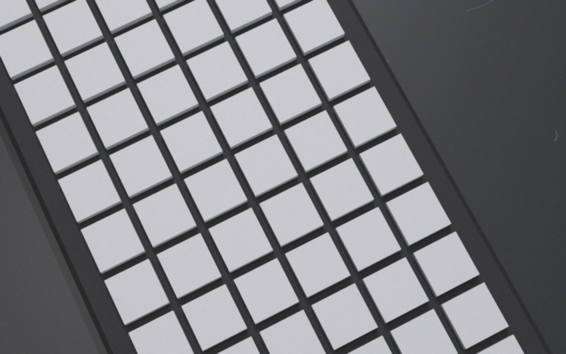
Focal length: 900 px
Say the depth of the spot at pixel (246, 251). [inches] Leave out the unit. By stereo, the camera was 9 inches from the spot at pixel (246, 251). 9
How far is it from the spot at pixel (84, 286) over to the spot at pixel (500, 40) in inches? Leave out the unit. 5.3
